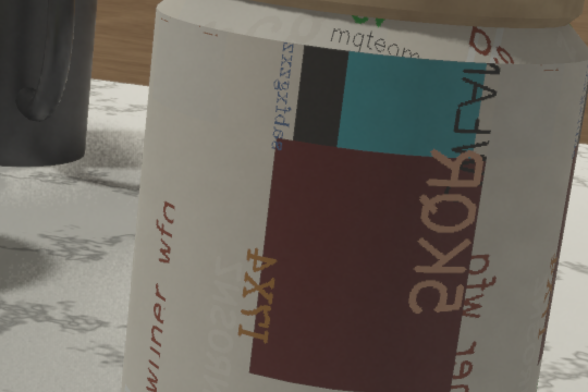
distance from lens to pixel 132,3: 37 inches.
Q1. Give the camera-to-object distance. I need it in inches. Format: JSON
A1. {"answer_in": 37}

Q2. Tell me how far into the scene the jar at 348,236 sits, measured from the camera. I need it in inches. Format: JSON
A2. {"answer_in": 7.9}

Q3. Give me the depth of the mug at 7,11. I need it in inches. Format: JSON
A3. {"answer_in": 18.2}

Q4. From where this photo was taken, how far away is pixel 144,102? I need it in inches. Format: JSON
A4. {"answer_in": 24.9}

